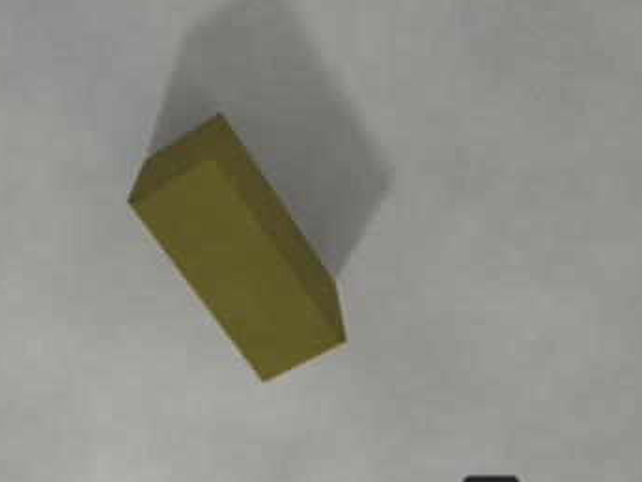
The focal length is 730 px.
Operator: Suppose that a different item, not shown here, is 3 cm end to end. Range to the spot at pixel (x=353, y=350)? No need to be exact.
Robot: 25 cm
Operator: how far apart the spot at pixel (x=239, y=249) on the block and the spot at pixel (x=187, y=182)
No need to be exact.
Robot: 2 cm
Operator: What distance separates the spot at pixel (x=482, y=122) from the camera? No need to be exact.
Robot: 22 cm
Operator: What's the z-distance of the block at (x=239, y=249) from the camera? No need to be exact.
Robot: 19 cm
